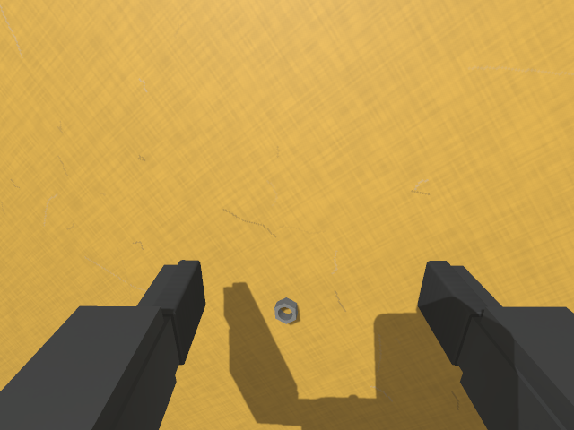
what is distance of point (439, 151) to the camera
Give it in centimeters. about 10.9 cm
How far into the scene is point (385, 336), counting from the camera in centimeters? about 13.6 cm
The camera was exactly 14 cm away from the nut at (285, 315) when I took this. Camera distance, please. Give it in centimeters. 14 cm
